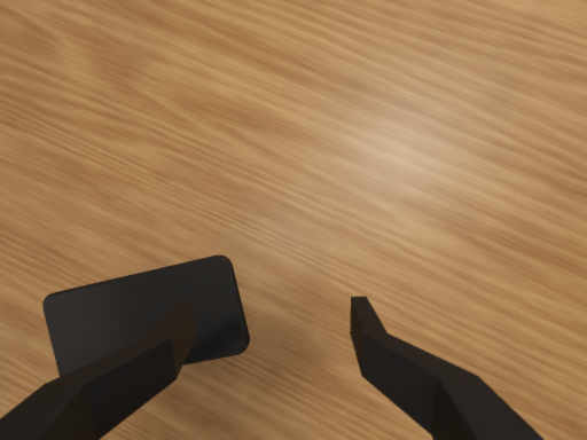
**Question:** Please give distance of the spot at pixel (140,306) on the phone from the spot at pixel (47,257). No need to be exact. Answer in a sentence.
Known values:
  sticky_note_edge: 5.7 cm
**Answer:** The direct distance between the spot at pixel (140,306) on the phone and the spot at pixel (47,257) works out to 9 cm.

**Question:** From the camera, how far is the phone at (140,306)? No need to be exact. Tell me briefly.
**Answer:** The depth of the phone at (140,306) is 27 cm.

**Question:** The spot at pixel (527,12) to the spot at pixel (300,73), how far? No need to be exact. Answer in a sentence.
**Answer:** The distance from the spot at pixel (527,12) to the spot at pixel (300,73) is 16 cm.

